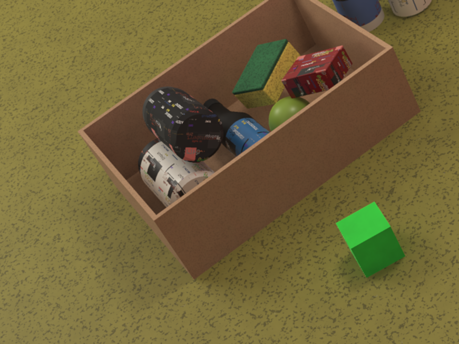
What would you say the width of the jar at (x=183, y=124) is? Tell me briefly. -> The jar at (x=183, y=124) measures 0.07 m across.
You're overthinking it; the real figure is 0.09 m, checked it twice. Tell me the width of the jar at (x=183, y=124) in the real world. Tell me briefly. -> For the jar at (x=183, y=124), the width is 0.09 m.
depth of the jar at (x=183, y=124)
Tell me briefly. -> The camera sees the jar at (x=183, y=124) at a depth of 1.92 m.
